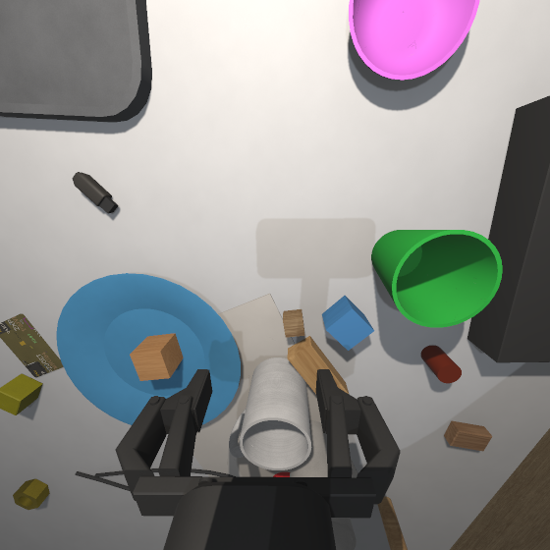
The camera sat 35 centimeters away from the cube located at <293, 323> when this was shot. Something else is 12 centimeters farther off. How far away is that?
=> 47 centimeters.
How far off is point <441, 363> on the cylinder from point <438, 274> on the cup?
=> 13.9 centimeters.
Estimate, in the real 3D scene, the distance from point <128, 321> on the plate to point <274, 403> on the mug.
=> 26.7 centimeters.
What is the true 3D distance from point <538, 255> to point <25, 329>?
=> 75.5 centimeters.
